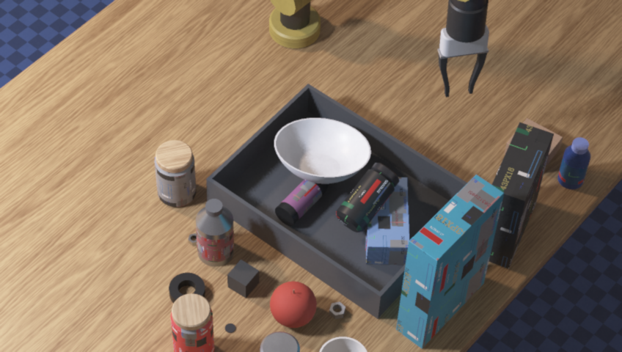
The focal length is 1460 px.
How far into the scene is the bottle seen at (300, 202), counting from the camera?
Around 2.69 m
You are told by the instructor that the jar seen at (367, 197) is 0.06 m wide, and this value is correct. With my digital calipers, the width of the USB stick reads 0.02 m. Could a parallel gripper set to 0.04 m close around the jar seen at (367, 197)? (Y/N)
N
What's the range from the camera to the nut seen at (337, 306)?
Around 2.61 m
